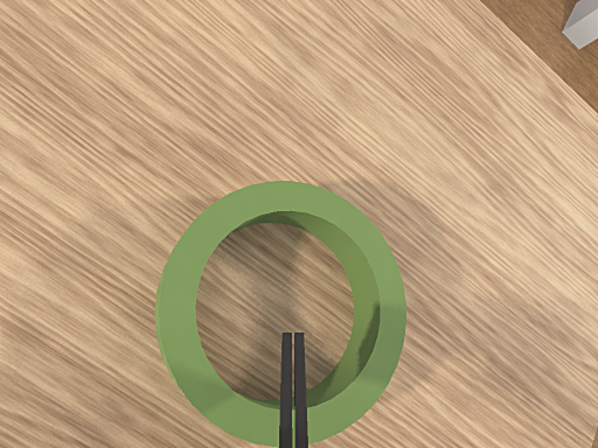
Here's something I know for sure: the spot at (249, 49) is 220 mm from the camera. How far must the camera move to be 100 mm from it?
120 mm
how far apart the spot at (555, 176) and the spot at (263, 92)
around 185 mm
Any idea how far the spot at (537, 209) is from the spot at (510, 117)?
around 57 mm
